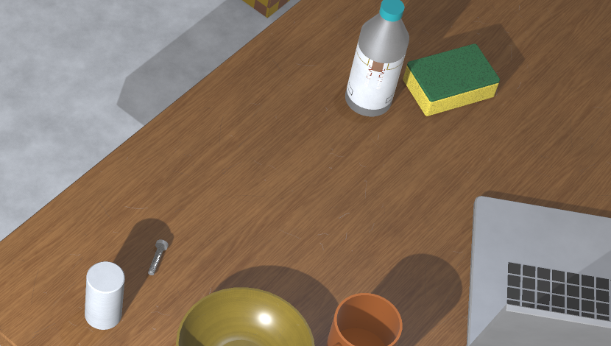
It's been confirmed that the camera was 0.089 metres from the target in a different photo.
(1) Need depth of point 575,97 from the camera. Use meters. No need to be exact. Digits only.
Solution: 2.2
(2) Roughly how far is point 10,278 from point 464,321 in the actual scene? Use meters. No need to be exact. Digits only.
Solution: 0.6
